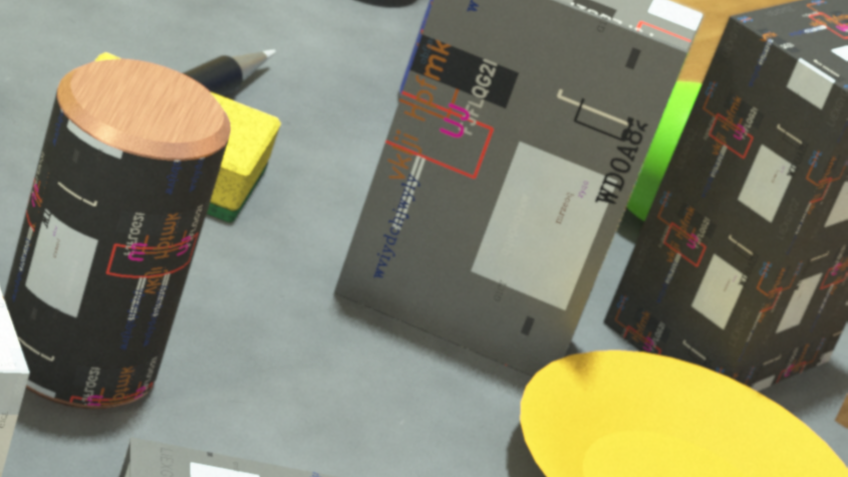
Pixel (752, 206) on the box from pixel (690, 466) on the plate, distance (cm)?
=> 11.2
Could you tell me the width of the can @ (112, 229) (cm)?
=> 6.4
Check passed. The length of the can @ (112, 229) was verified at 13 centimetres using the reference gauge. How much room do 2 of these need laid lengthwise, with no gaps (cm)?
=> 26
